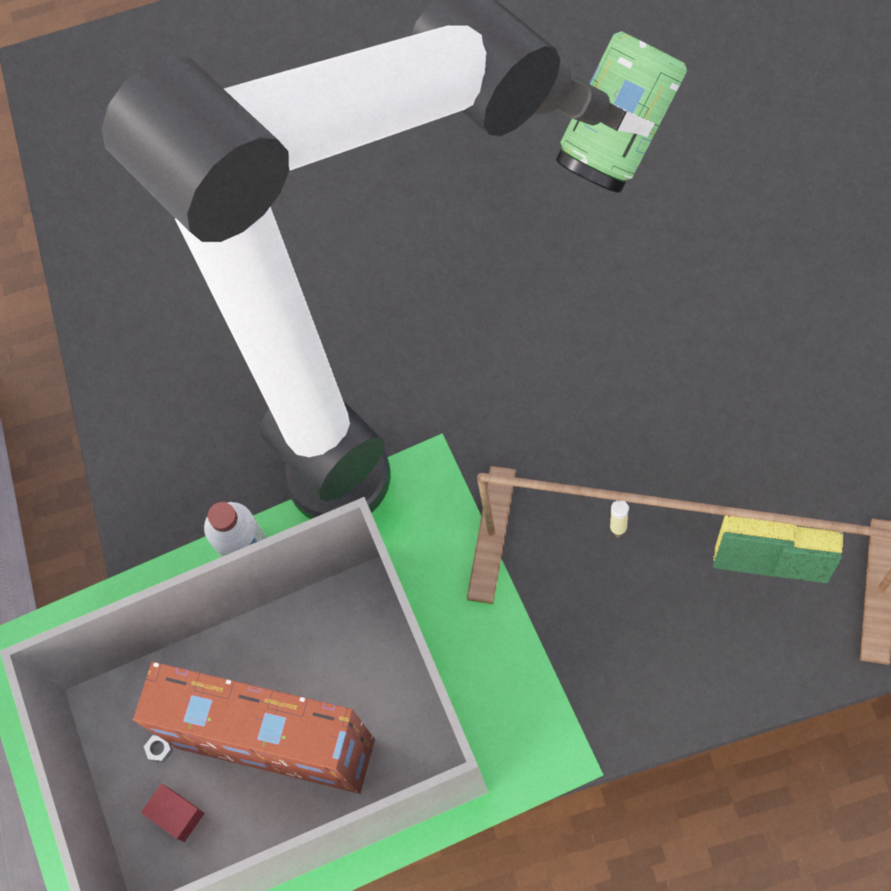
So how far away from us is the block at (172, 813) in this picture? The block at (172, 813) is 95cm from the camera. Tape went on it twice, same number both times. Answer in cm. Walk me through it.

Distance from the camera ~ 95.0 cm (from the question)
There's nothing to calculate: the depth is 95.0 cm.
